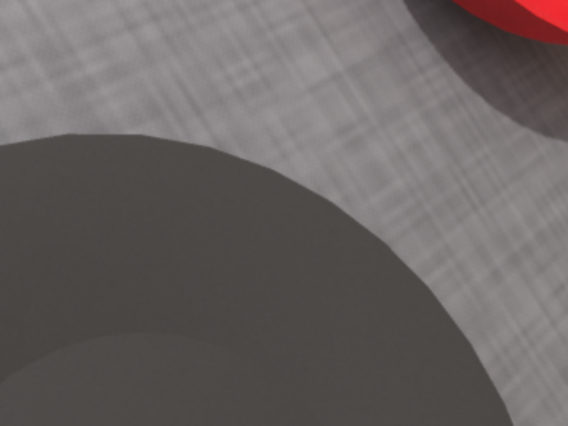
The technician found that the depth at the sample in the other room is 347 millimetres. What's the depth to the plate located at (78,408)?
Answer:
Roughly 155 millimetres.
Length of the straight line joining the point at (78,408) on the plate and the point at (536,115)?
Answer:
Roughly 196 millimetres.
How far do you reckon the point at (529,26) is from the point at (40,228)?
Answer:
Roughly 163 millimetres.
